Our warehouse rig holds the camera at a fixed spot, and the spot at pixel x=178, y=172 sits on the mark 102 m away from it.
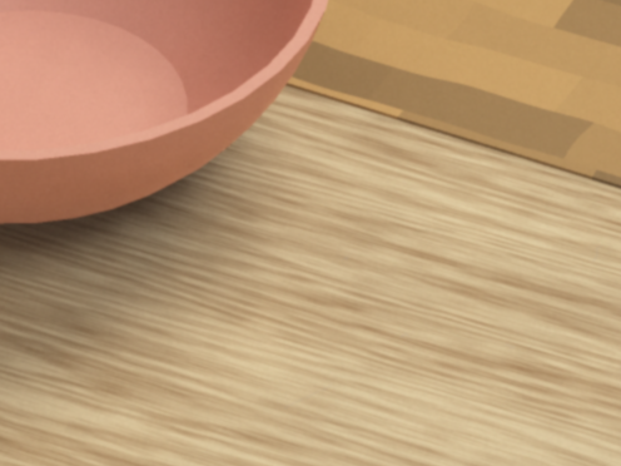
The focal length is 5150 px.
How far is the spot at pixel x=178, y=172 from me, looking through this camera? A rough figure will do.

That 102 m doesn't fit this picture. I'd estimate 102 cm.

